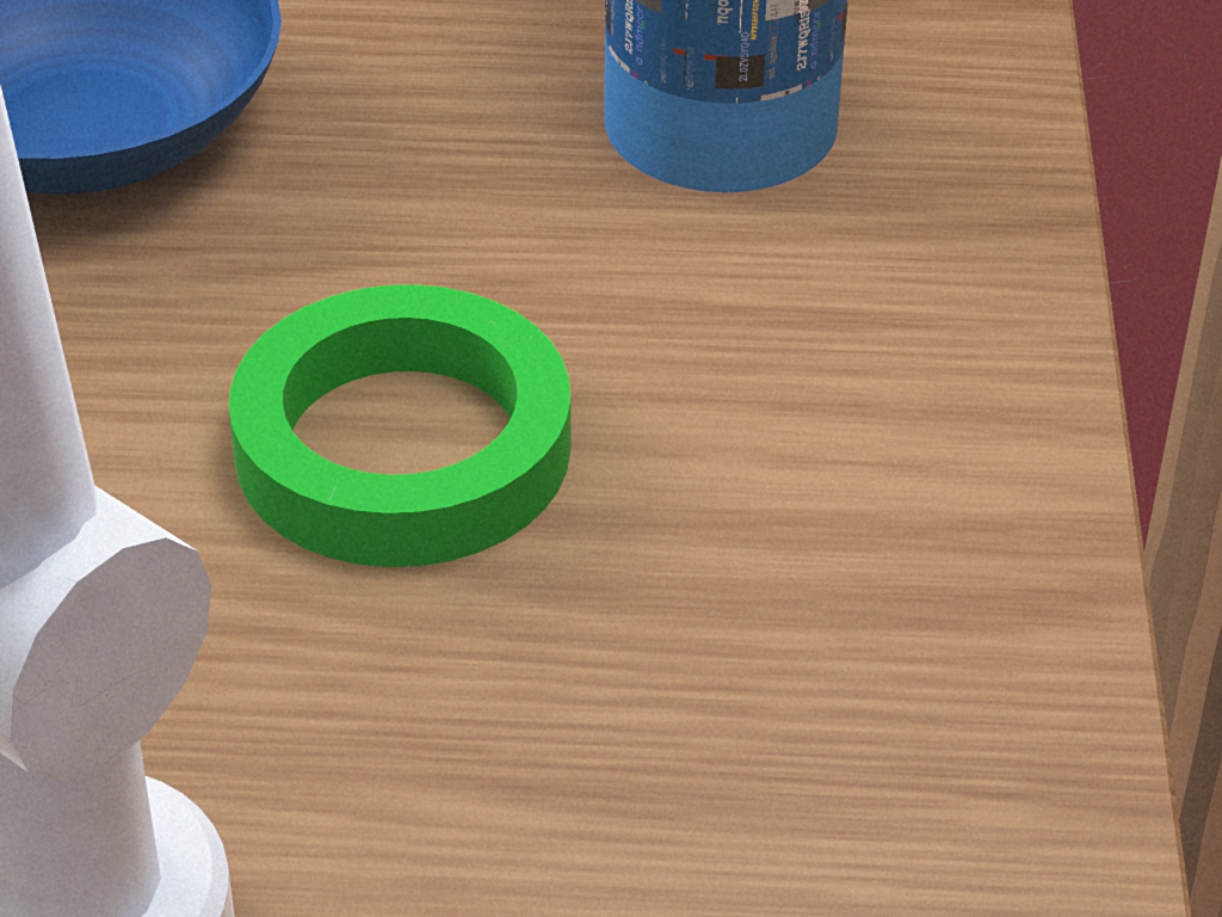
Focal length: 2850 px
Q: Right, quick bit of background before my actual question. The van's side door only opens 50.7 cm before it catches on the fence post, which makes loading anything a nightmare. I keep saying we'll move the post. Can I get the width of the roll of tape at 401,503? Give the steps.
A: Distance ≈ 91.0 cm
Opposite edges: (230, 425), (569, 425)
Size in the image = 569 - 230 = 339 px
Actual size = distance × size in the image / focal length = 91.0 × 339 / 2850 = 10.8 cm
